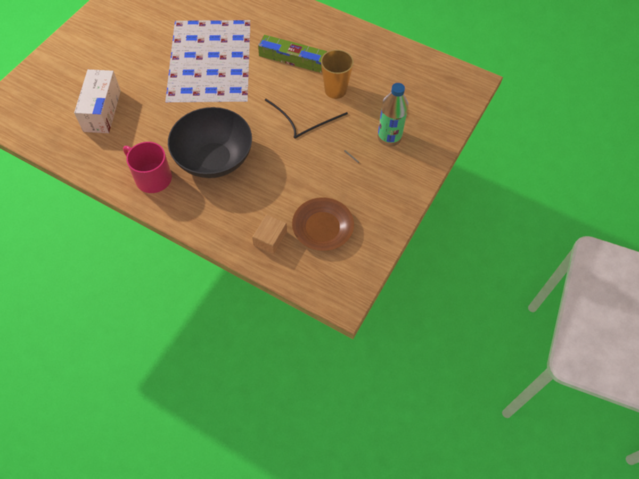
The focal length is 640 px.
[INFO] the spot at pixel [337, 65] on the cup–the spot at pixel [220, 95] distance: 0.3 m
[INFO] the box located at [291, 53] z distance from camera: 1.7 m
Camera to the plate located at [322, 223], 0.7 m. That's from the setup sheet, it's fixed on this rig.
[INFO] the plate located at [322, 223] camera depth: 0.7 m
